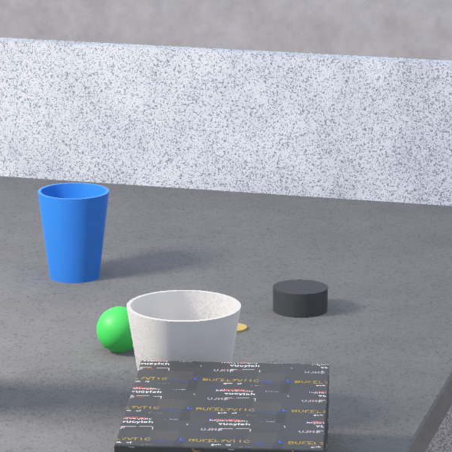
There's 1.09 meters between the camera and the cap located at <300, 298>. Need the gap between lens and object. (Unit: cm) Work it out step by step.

Distance ≈ 109.0 cm, as given
So the depth is 109.0 cm.
